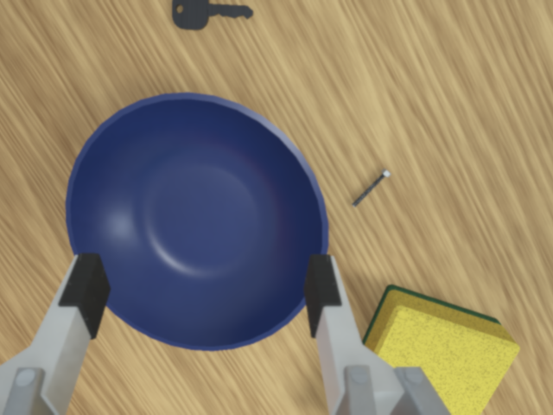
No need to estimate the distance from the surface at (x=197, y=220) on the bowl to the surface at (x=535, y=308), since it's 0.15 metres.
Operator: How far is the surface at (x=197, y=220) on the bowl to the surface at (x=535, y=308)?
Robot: 0.15 metres
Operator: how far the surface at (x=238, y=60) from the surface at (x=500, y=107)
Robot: Around 0.102 metres
